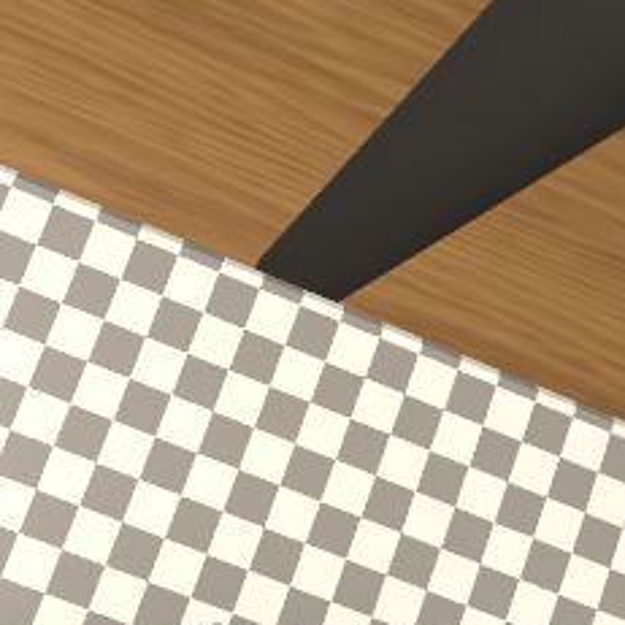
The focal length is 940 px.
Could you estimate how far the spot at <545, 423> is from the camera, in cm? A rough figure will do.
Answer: 25
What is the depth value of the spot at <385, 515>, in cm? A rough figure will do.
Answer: 24
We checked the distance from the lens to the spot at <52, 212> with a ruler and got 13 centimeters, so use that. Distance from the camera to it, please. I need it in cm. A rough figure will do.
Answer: 13
